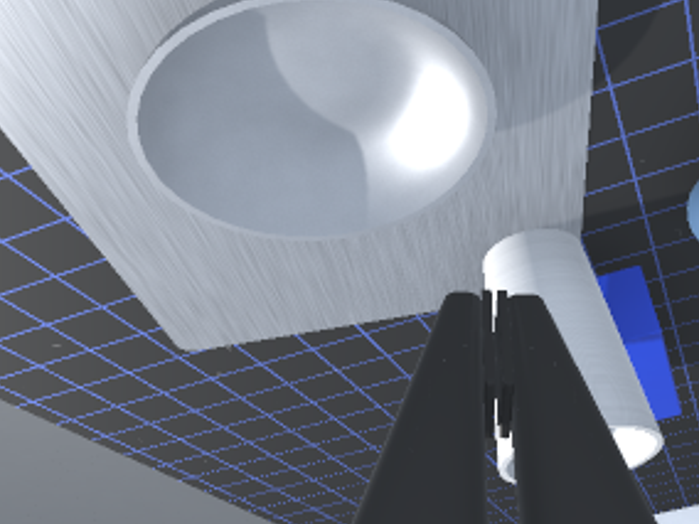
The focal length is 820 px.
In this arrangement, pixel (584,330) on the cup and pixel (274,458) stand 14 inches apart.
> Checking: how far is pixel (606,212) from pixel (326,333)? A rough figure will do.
around 7 inches
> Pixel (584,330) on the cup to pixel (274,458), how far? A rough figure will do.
14 inches
